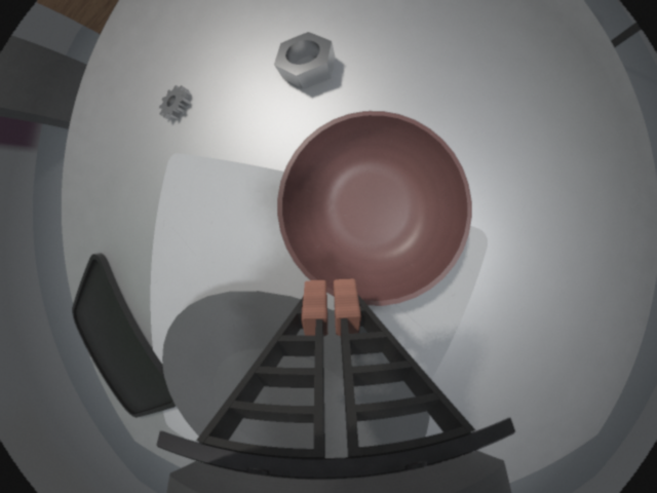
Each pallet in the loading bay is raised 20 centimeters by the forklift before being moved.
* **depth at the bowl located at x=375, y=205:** 14.6 centimeters
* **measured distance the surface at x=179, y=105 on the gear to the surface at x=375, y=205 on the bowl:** 19 centimeters
